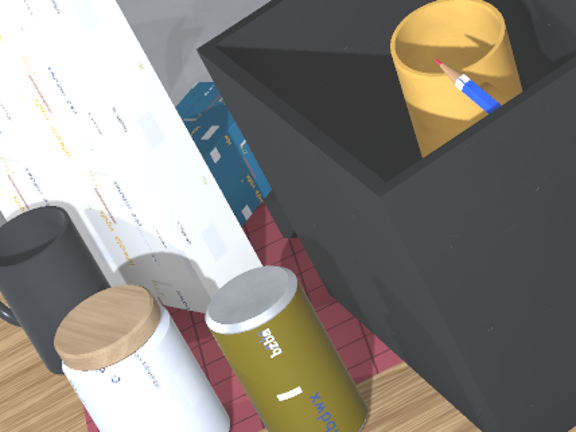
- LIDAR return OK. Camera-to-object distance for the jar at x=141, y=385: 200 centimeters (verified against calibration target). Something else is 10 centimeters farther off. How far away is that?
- 210 centimeters
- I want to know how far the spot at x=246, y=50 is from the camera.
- 205 centimeters
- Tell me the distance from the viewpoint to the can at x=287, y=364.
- 195 centimeters
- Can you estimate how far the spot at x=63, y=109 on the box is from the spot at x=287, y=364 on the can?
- 29 centimeters
